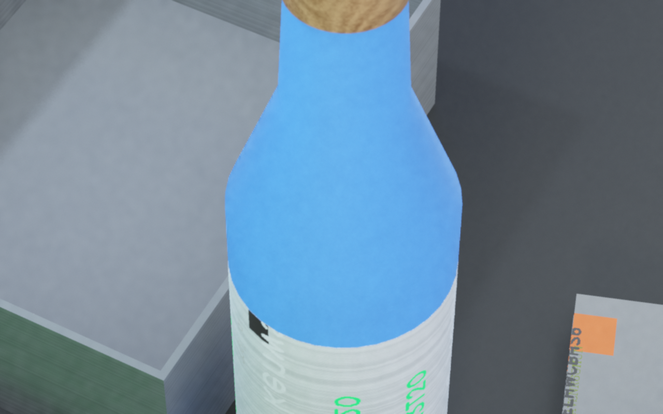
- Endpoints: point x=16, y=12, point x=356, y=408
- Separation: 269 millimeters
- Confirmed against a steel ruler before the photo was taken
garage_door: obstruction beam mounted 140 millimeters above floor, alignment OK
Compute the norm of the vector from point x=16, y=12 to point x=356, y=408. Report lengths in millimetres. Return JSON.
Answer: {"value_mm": 269}
